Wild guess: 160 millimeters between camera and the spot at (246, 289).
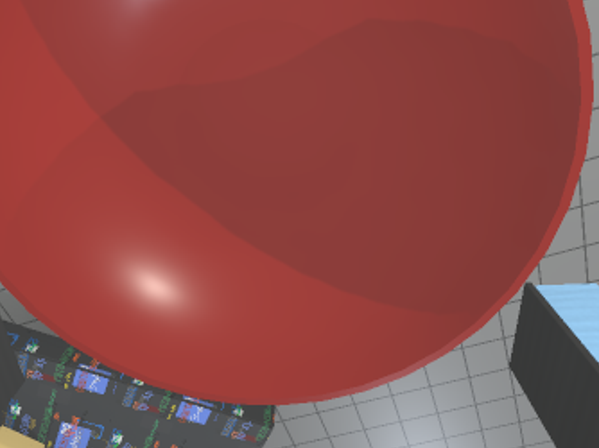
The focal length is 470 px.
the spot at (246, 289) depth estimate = 189 millimeters
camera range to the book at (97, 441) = 238 millimeters
